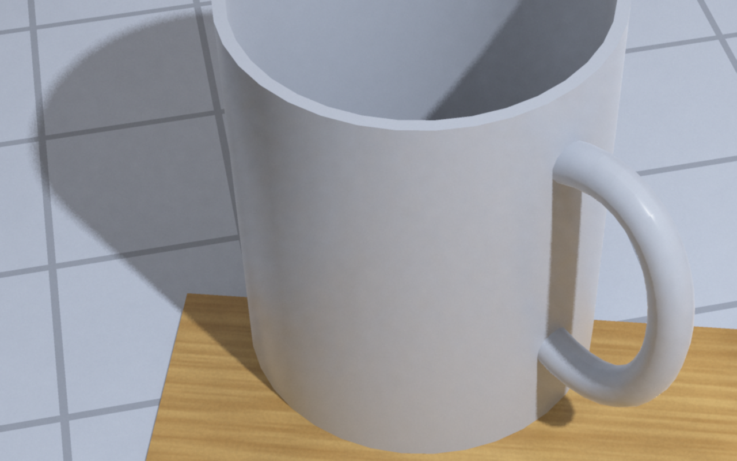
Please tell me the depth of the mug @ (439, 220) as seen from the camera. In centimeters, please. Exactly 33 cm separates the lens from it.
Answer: 33 cm
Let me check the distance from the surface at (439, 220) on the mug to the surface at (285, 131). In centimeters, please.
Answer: About 3.6 cm
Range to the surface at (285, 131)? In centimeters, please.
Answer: About 32.5 cm
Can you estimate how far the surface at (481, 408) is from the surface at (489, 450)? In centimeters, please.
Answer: About 1.5 cm
